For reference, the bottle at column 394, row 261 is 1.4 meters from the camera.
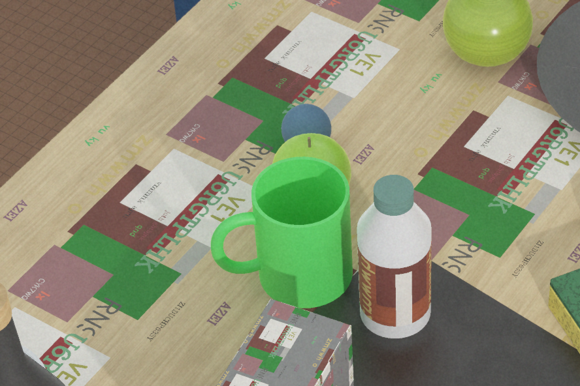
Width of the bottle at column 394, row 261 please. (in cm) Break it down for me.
Distance = 140.0 cm, as given
Endpoints: (358, 256), (430, 256)
Apparent span = 430 − 358 = 72 px
Focal length ≈ 1880 px
True span = distance × apparent span ÷ focal length = 140.0 × 72 ÷ 1880 = 5.4 cm
